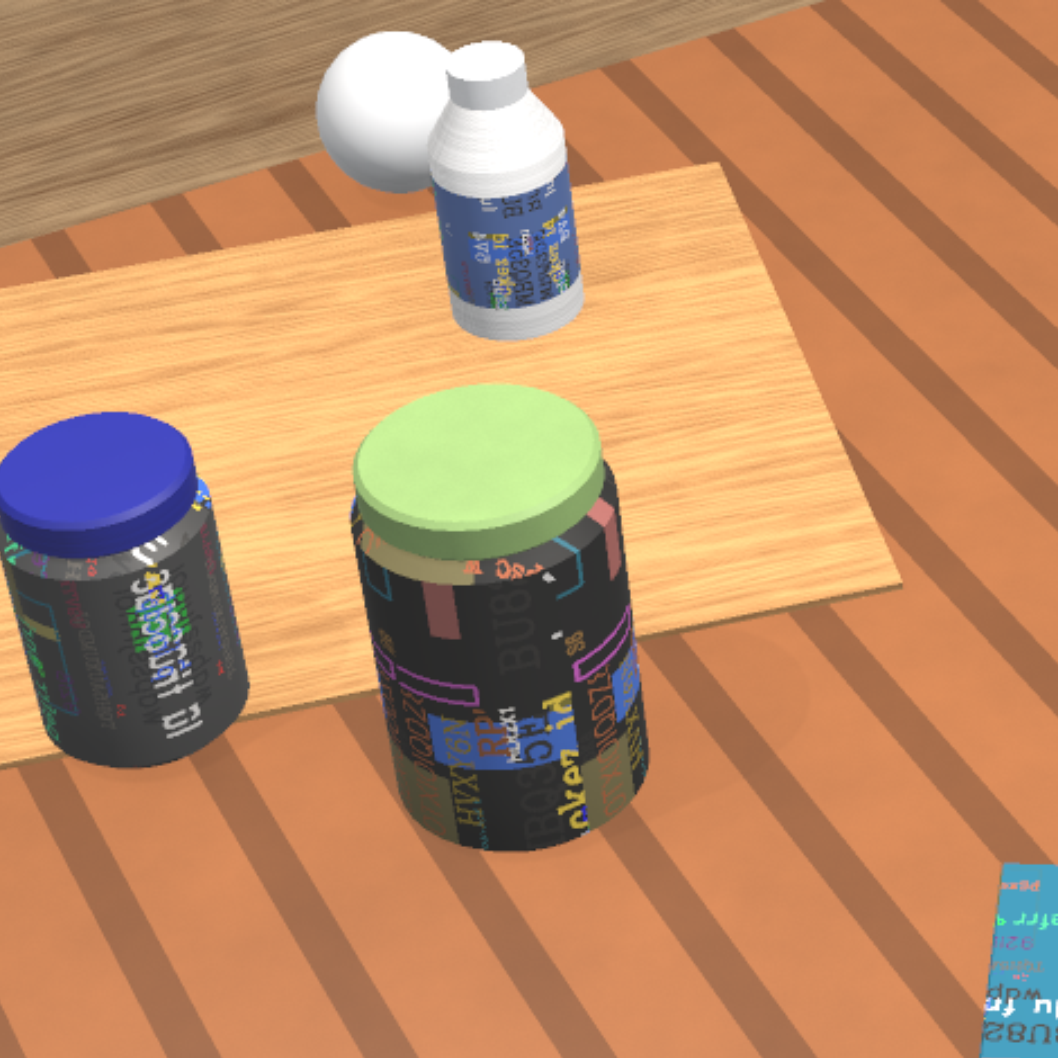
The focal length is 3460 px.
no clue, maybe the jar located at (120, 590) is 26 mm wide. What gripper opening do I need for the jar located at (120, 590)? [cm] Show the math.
Depth ≈ 113.0 cm
Edge pixels: (17, 616), (224, 564)
Size in pixels = √((224 - 17)² + (616 - 564)²) = 213 px
Physical size = depth · size in pixels / focal length = 113.0 · 213 / 3460 = 7.0 cm
